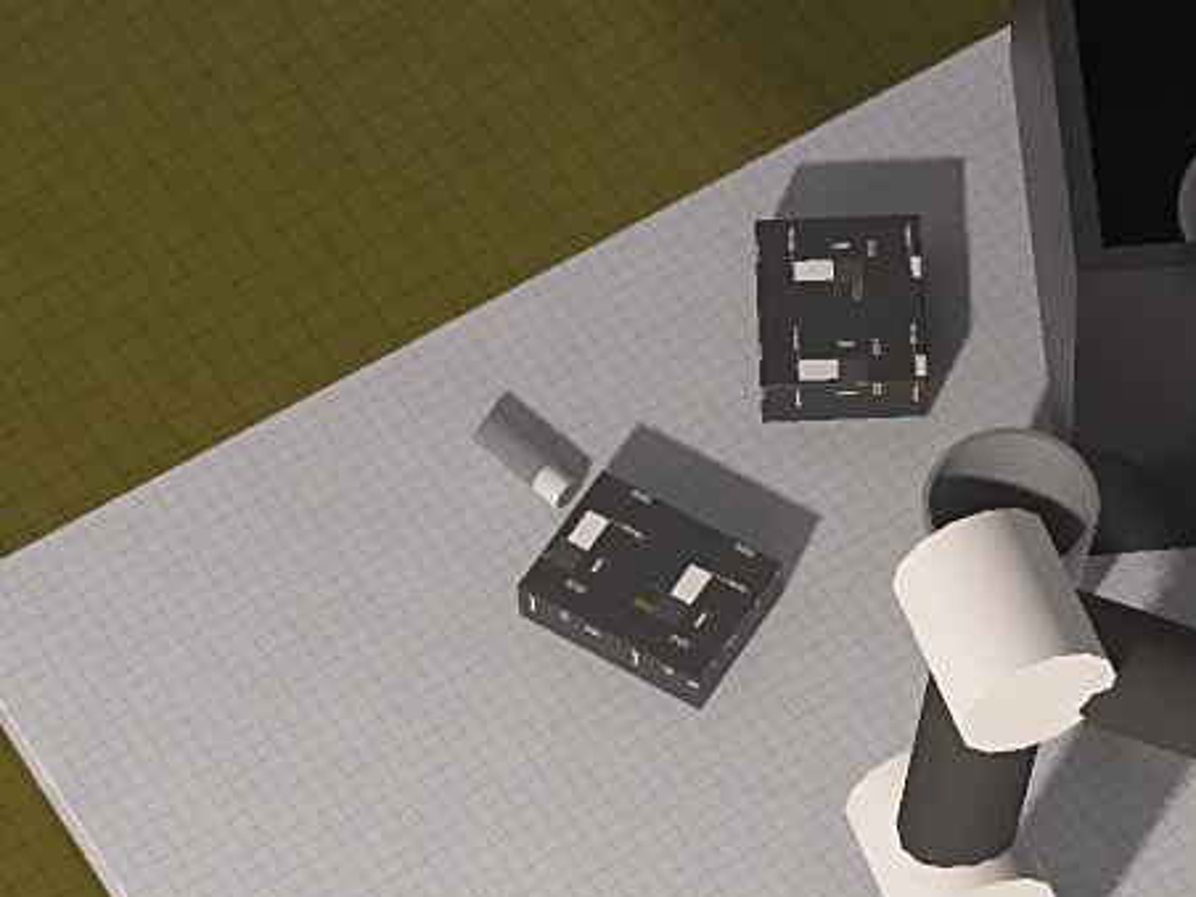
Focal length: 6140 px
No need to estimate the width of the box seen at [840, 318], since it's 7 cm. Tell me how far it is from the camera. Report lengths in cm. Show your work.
Actual size = 7.0 cm (given)
Edge pixels: (757, 321), (921, 315)
Size in the image = sqrt((921 - 757)**2 + (321 - 315)**2) = 164 px
Distance = focal length * actual size / size in the image = 6140 * 7.0 / 164 = 262.1 cm
